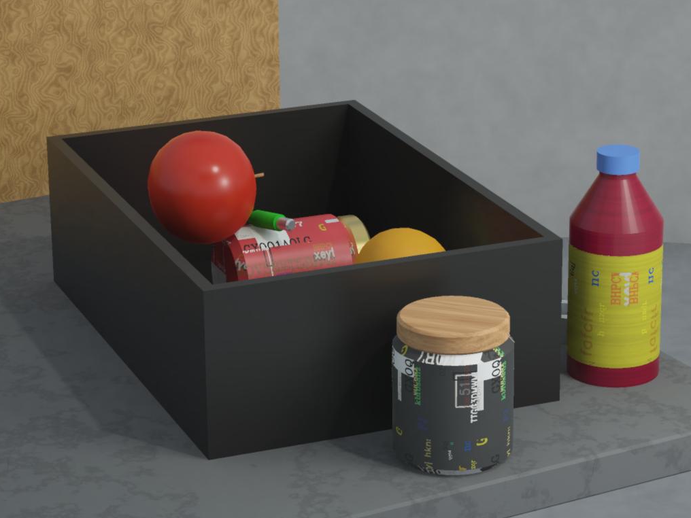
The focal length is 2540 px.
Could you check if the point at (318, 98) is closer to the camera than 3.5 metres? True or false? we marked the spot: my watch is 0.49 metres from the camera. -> false
